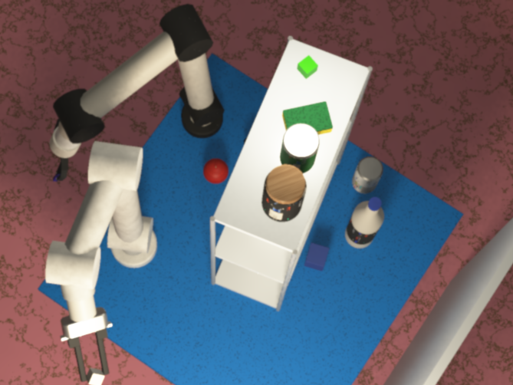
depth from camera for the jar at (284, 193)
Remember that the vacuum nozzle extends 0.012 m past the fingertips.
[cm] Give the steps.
Real span ≈ 8.0 cm
Edge pixels: (263, 189), (303, 196)
Span in pixels = √((303 − 263)² + (196 − 189)²) = 41 px
Focal length ≈ 1130 px
Distance = focal length × real span / span in pixels = 1130 × 8.0 / 41 = 220.5 cm
